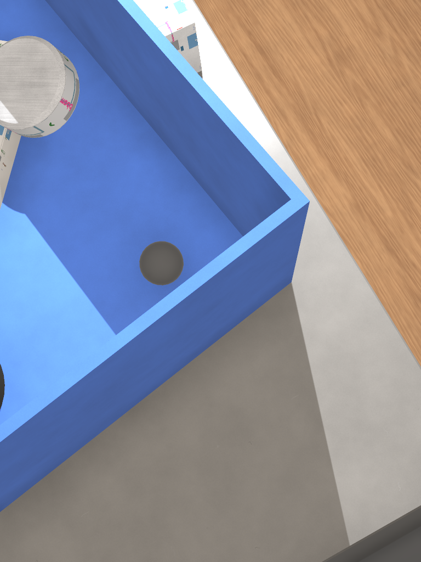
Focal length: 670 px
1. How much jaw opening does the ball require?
0.039 meters.
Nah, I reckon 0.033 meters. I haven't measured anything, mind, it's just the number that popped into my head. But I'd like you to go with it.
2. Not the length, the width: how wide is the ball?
0.039 meters.
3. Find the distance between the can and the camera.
0.586 meters.
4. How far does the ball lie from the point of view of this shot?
0.584 meters.
